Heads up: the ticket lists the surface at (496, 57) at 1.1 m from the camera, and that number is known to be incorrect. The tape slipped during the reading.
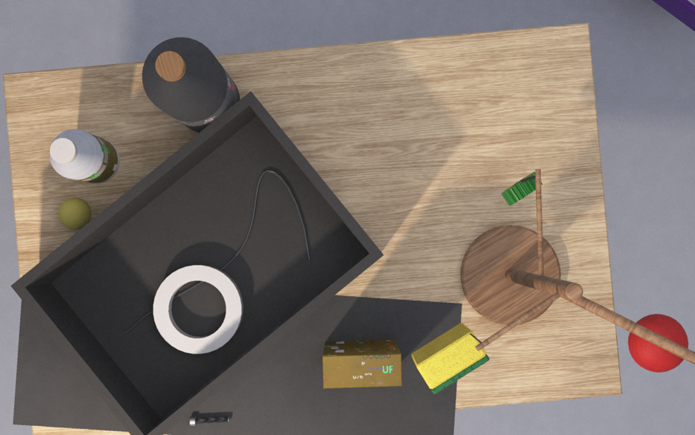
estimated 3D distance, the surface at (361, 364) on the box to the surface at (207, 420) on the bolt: 0.28 m
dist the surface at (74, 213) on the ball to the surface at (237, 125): 0.24 m
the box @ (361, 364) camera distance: 1.27 m
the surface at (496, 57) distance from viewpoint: 1.45 m
